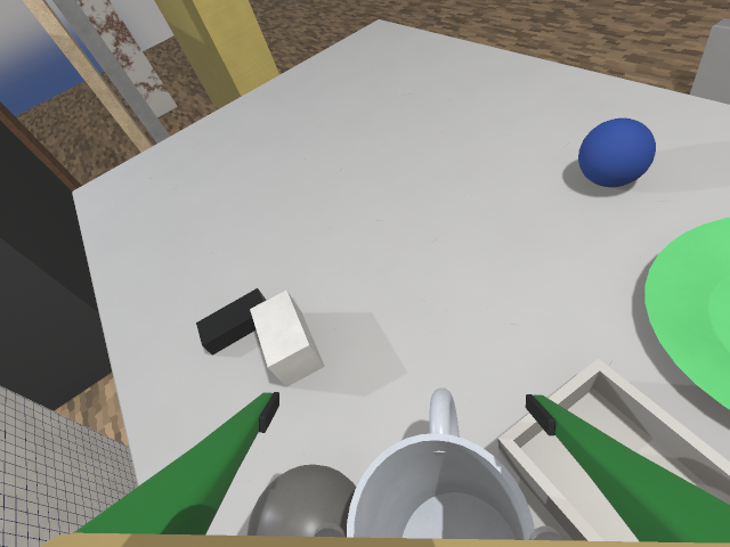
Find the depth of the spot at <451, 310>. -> around 0.334 metres
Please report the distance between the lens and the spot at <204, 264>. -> around 0.453 metres
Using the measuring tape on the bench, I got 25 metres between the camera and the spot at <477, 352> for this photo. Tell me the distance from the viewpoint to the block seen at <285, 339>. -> around 0.316 metres
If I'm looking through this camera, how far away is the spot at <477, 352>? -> It looks closer to 0.305 metres, so I'd double-check that 25 metres.
